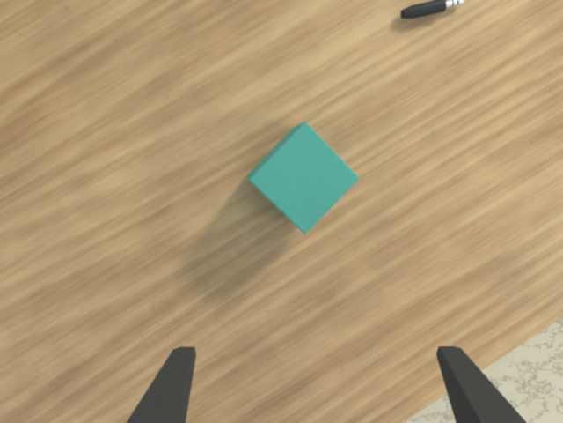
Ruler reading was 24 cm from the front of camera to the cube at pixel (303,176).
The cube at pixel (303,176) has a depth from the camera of 24 cm.
